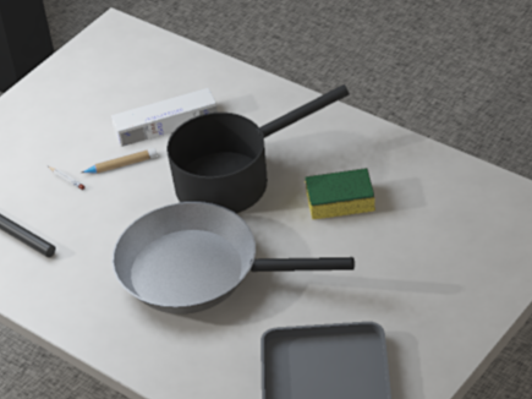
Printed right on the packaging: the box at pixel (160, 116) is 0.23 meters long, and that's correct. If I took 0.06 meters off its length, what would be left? Going by the figure you gave, it's 0.17 meters.
